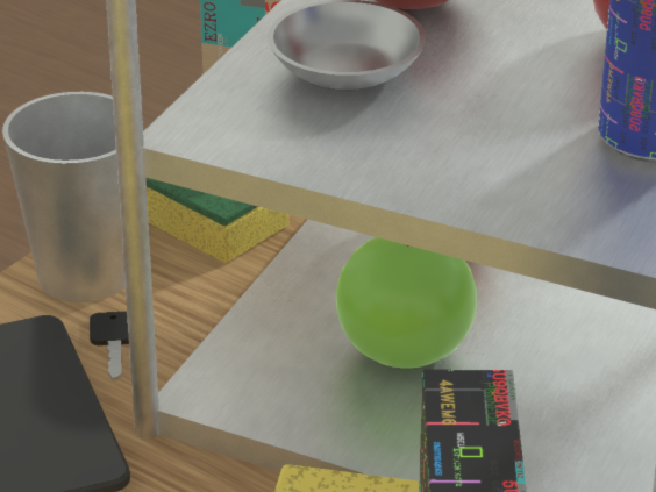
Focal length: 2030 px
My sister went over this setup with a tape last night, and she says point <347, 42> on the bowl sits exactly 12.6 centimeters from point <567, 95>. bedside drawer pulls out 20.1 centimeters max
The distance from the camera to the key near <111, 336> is 120.3 centimeters.
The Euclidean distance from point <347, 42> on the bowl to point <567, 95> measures 12.6 centimeters.
